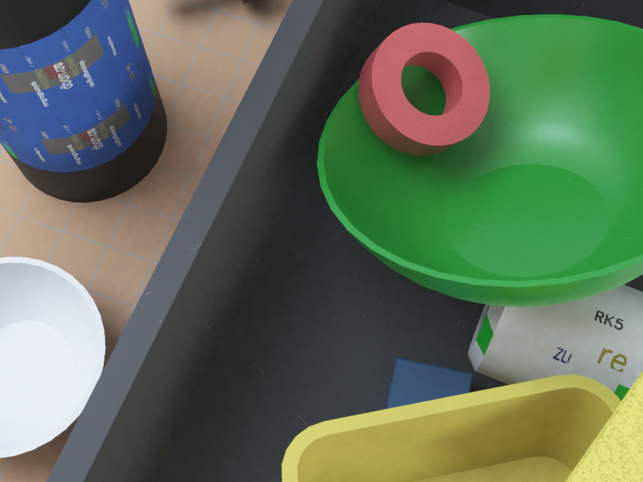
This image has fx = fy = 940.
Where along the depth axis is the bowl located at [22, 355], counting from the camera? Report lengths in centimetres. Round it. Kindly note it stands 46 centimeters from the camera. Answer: 46 centimeters.
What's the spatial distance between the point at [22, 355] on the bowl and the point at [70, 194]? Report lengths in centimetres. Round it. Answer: 8 centimeters.
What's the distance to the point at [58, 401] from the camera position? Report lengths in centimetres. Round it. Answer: 45 centimeters.
